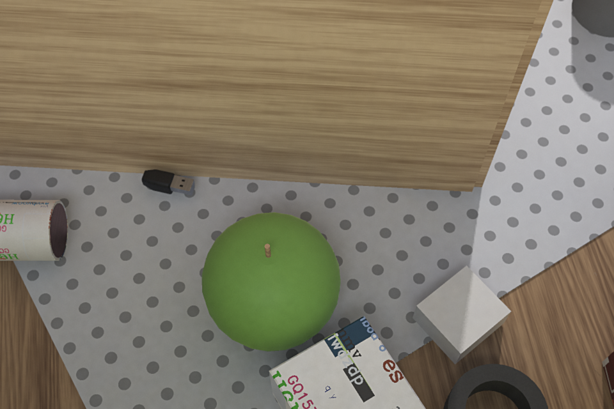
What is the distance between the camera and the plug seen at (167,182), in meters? Around 0.463 metres
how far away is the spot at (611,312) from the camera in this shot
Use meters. Around 0.438 metres
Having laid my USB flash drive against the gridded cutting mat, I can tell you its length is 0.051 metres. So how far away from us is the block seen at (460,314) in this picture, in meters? Around 0.417 metres
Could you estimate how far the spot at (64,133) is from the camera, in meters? Around 0.445 metres
